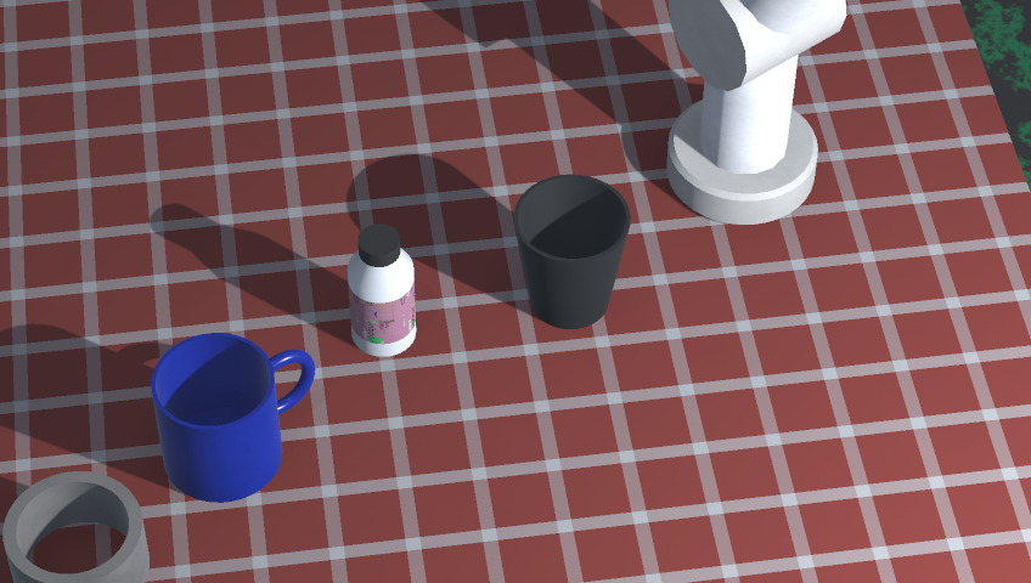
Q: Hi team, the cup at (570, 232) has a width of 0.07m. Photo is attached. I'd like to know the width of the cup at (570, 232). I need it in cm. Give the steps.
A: Real span = 7.0 cm (your figure)
No estimate is needed, so the answer is 7.0 cm.
